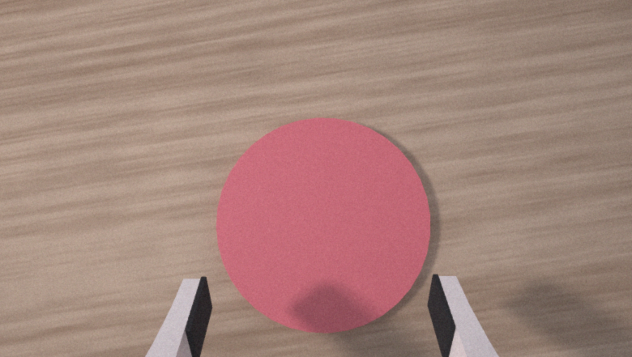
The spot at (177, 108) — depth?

approx. 203mm

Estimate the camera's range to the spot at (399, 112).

approx. 197mm

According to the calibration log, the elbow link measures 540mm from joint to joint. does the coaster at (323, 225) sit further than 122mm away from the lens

yes

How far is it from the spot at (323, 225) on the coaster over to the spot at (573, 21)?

approx. 149mm

